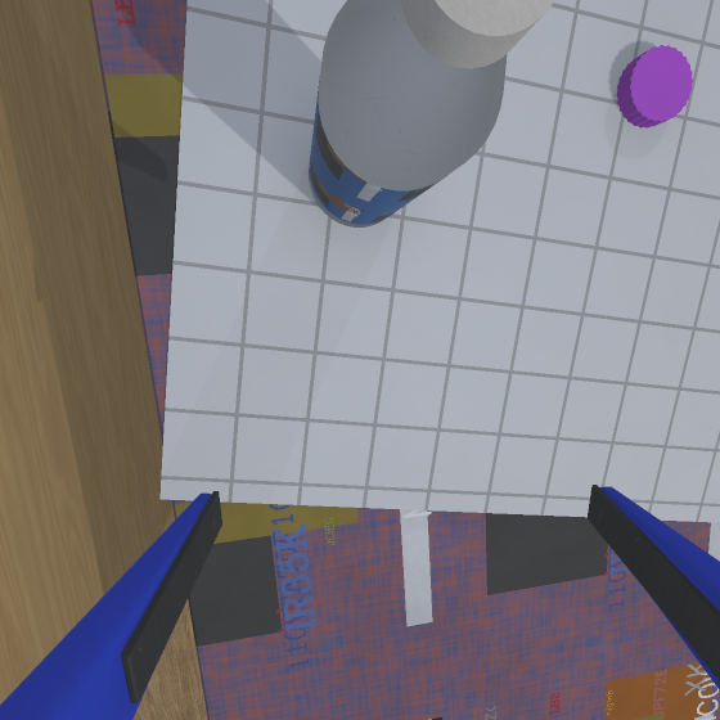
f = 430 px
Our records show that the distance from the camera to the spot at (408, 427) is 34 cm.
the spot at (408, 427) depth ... 34 cm
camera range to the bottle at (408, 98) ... 13.1 cm
